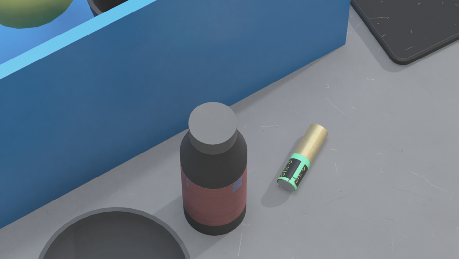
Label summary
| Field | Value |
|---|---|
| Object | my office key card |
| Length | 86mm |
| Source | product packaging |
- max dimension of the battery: 52mm.
